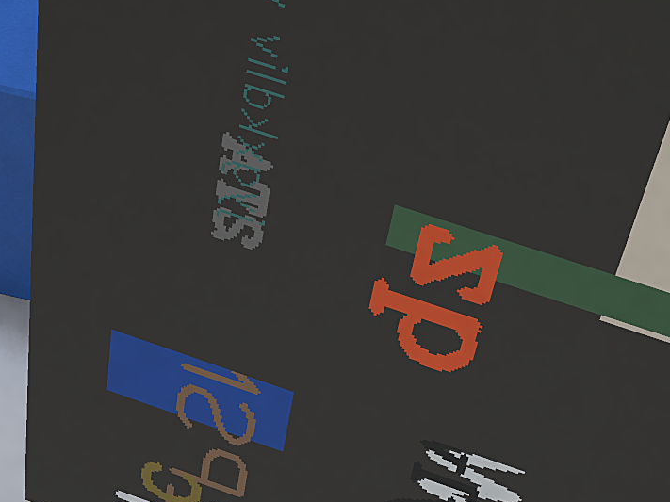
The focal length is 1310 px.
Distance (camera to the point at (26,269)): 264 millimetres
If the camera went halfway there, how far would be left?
That comes to 132 millimetres.
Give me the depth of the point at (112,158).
121 millimetres.
